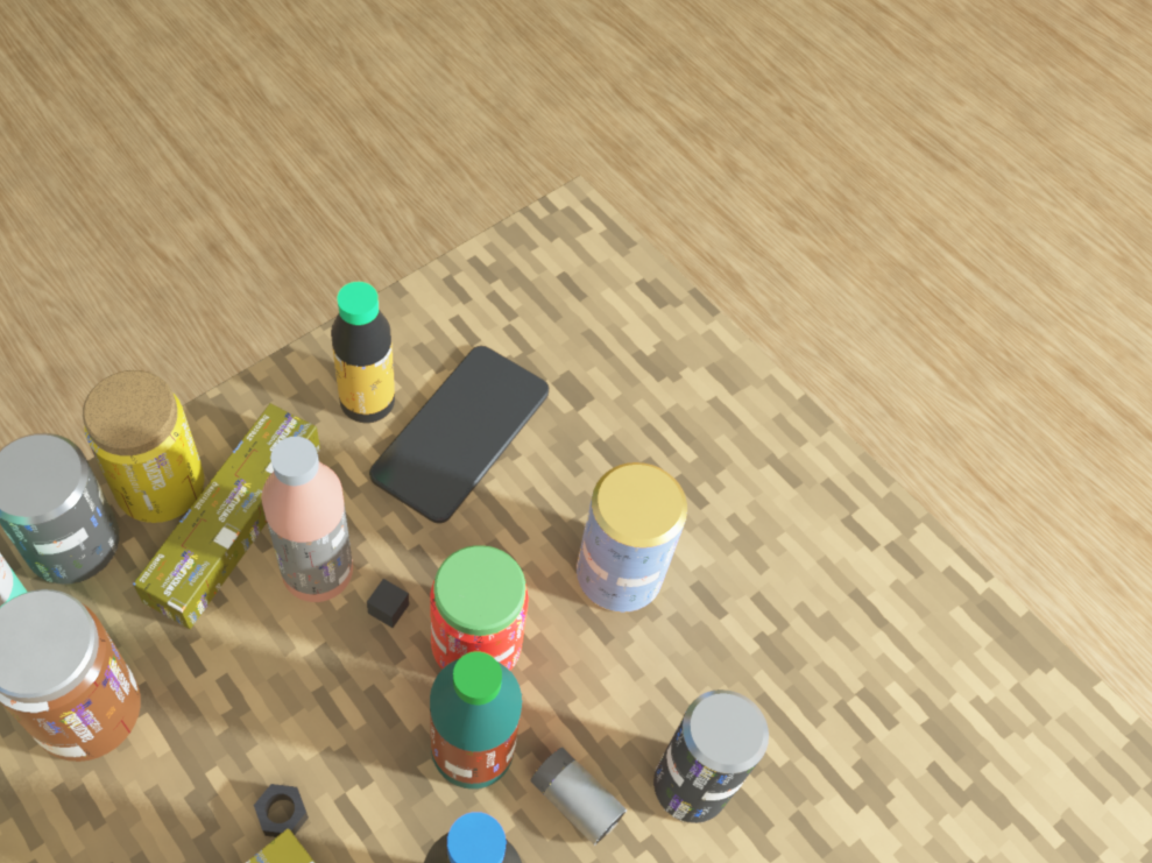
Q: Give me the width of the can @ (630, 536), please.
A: 2.4 inches
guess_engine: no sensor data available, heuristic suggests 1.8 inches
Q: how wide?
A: 2.4 inches
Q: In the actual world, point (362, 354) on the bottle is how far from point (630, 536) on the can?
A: 9.8 inches
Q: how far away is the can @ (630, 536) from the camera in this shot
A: 34 inches
